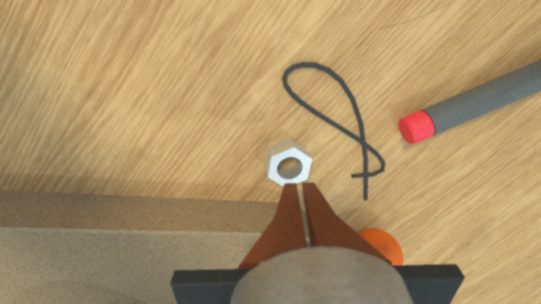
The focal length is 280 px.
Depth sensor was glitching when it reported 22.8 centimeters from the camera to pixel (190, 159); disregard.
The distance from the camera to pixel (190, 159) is 17.8 centimeters.
